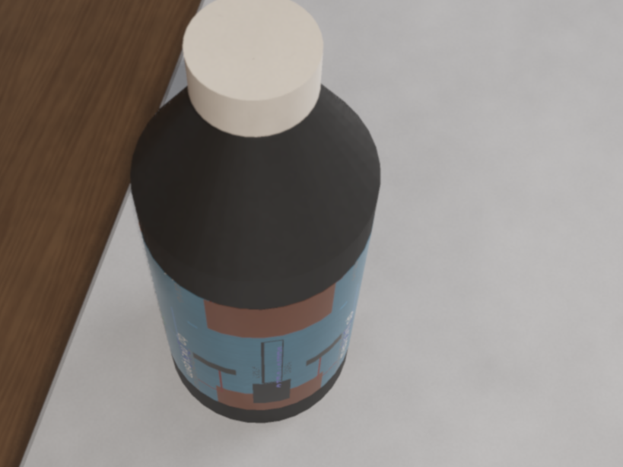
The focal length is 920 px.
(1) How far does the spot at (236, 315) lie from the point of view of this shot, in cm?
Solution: 24.2 centimeters
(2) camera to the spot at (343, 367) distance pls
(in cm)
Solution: 33.4 centimeters
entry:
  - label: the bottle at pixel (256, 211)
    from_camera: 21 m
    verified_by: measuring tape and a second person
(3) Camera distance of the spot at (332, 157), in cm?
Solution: 21.9 centimeters
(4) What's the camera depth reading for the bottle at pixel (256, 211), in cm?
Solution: Roughly 21.4 centimeters. The 21 m figure must have the wrong number or unit.
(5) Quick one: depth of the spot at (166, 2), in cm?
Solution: 121.4 centimeters
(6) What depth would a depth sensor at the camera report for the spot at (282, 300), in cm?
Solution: 23.5 centimeters
